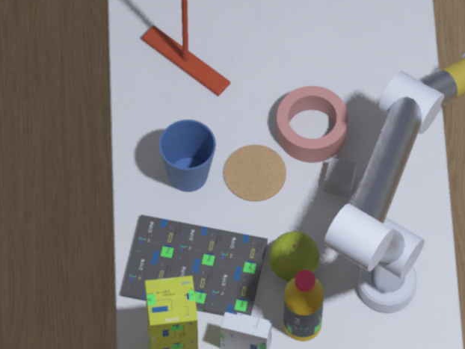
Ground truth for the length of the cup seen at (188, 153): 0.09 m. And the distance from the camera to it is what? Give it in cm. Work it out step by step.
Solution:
True span = 9.0 cm (your figure)
Edges: (187, 119), (187, 191)
Span in the image = 191 - 119 = 72 px
Focal length ≈ 2930 px
Distance = focal length × true span / span in the image = 2930 × 9.0 / 72 = 366.2 cm
